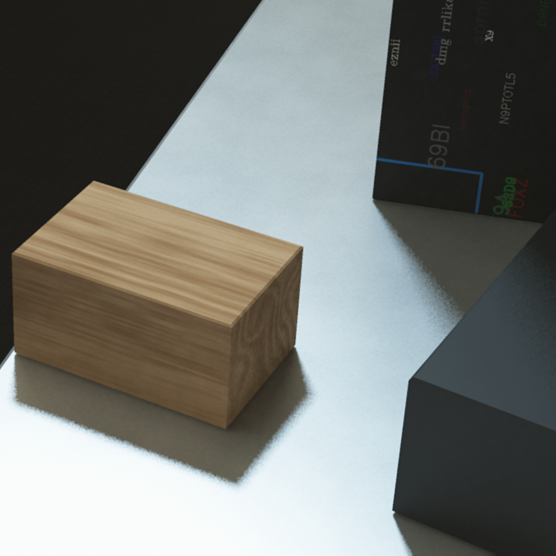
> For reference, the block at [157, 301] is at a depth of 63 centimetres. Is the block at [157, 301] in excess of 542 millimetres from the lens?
Yes.
